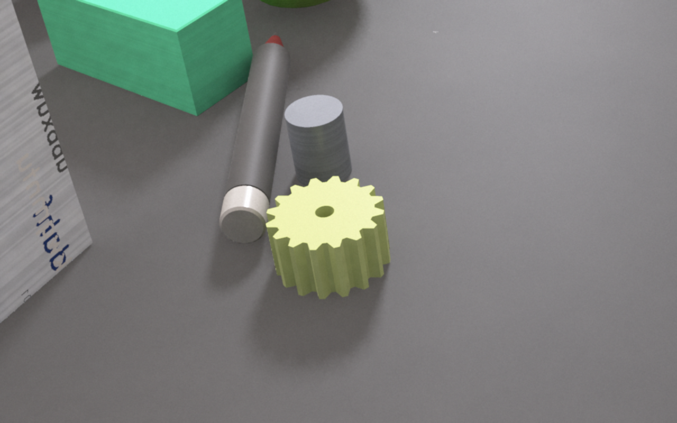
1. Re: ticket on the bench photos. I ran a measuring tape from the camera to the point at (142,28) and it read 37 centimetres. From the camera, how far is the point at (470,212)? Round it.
Roughly 32 centimetres
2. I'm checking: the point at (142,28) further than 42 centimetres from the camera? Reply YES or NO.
NO
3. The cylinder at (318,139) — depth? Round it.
Roughly 33 centimetres
